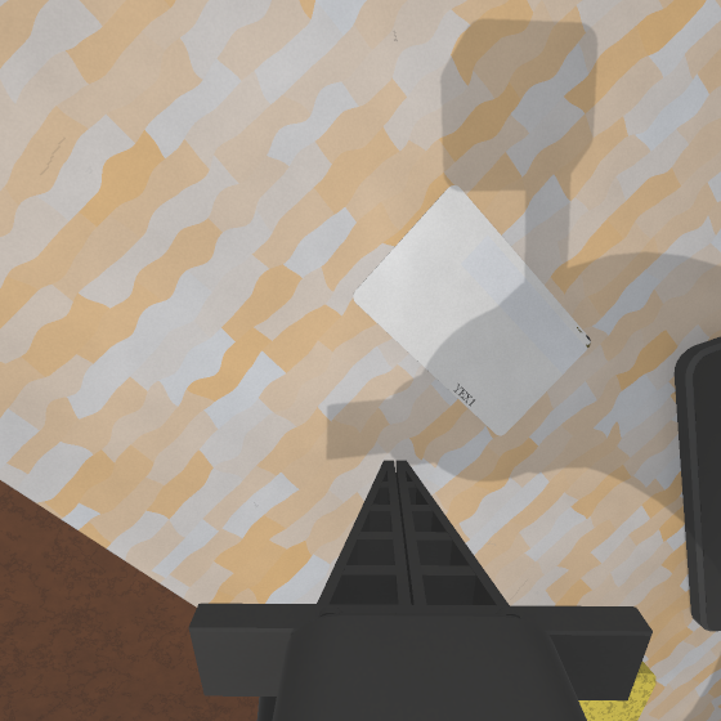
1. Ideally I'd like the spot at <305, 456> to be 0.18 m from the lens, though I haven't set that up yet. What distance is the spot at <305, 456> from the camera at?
Around 0.151 m.
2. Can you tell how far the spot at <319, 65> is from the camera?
0.122 m from the camera.
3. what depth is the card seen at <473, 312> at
0.147 m, roughly.
